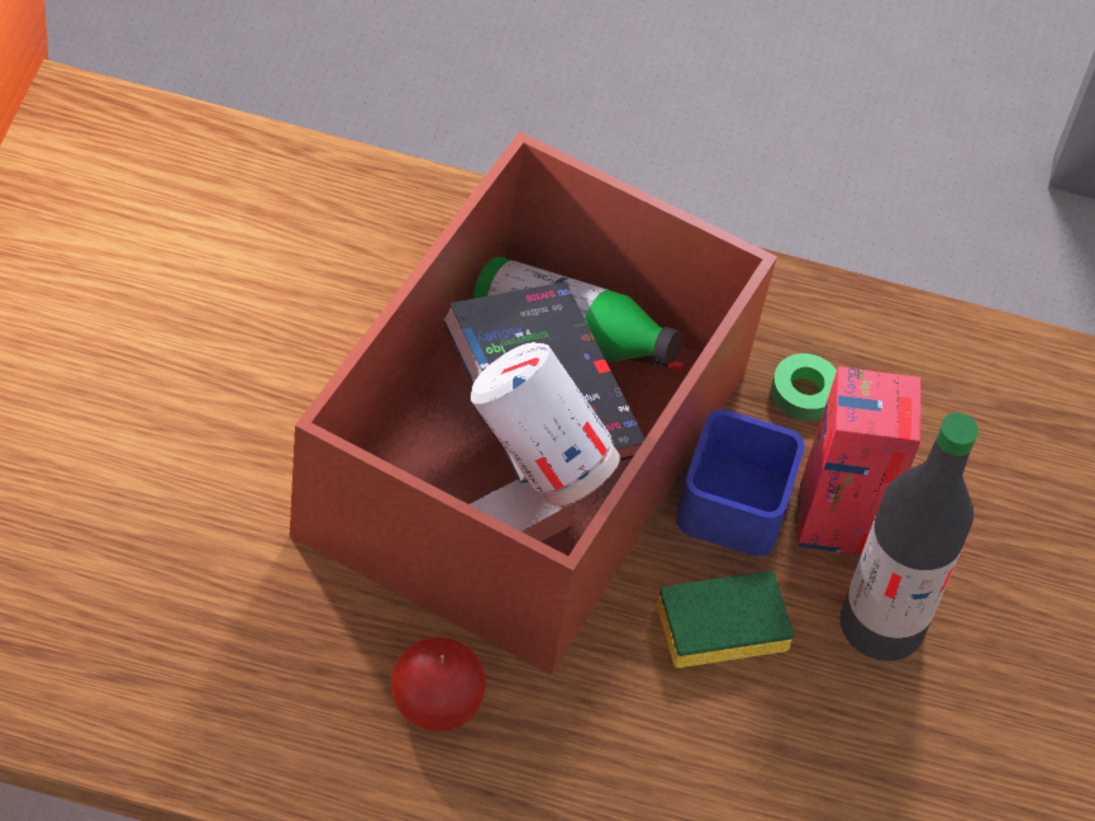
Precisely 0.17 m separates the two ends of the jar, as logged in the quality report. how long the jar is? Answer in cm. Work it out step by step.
Physical size = 17.0 cm (as stated)
There's nothing to calculate: the length is 17.0 cm.
